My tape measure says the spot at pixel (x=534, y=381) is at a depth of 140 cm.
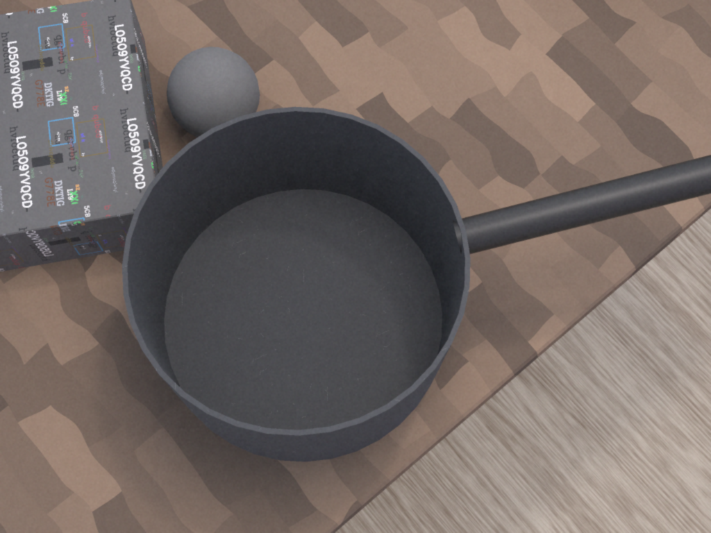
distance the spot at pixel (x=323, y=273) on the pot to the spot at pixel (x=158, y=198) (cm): 13.1
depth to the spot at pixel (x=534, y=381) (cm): 140
